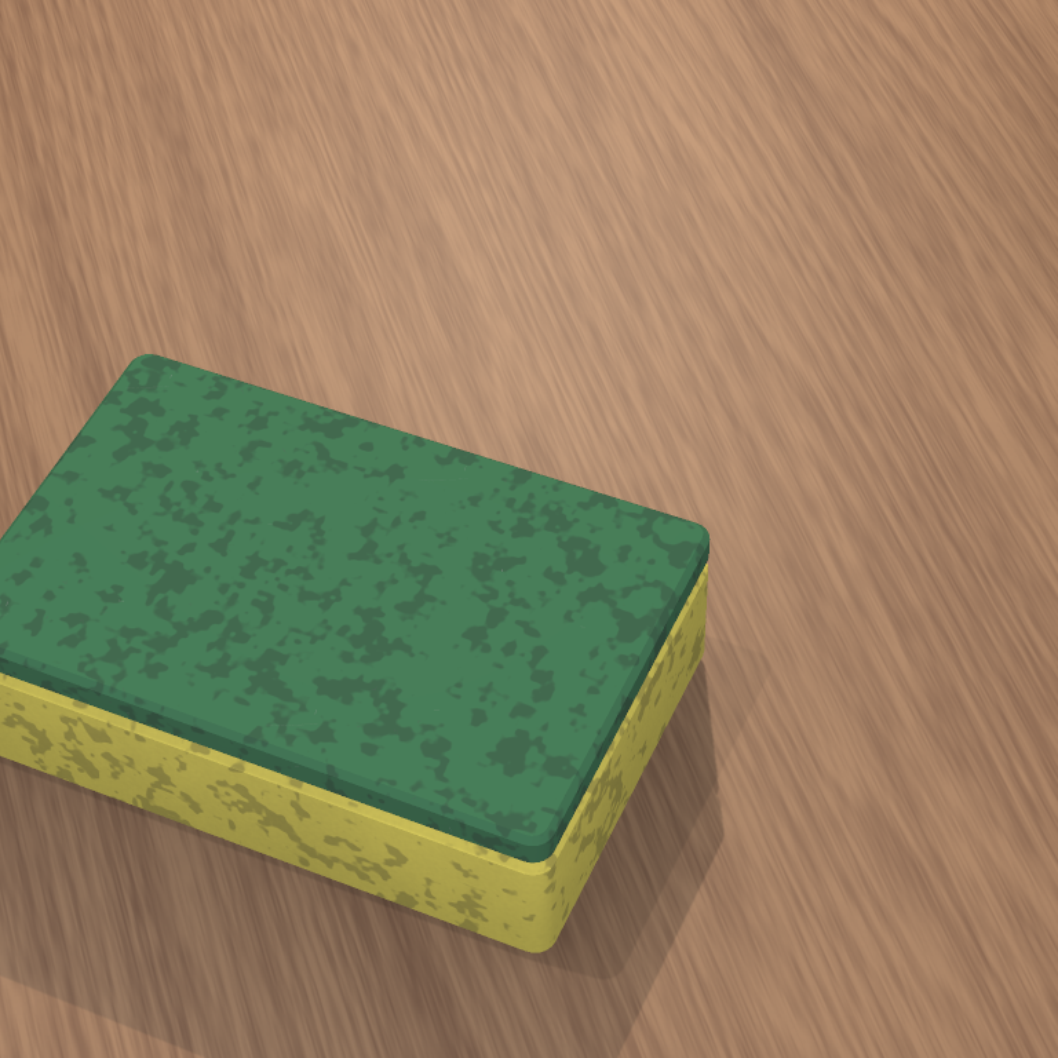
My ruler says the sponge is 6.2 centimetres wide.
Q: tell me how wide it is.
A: Measured across, the sponge comes to 6.2 centimetres.
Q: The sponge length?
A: The overall length of the sponge works out to 9.2 centimetres.
